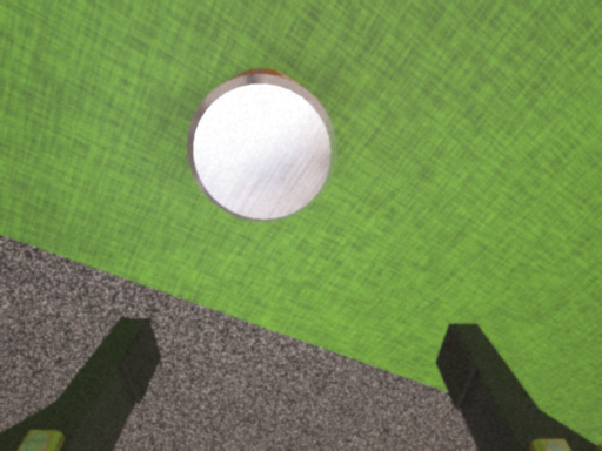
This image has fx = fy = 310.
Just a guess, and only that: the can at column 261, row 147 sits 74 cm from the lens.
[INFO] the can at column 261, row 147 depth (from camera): 15 cm
